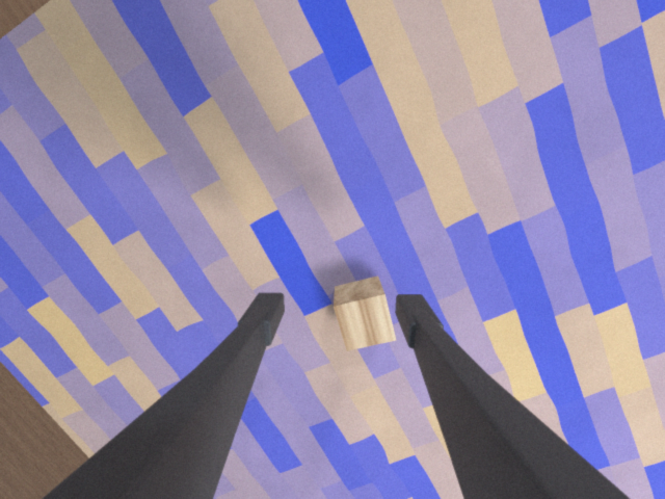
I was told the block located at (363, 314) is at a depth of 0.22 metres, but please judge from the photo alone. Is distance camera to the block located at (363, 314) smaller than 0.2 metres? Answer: yes
